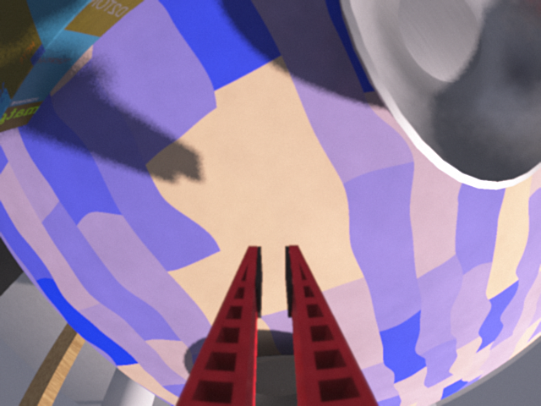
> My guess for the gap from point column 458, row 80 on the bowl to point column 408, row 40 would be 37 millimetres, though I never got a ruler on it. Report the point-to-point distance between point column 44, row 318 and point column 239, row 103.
~2559 millimetres
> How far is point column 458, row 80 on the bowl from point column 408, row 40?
~39 millimetres
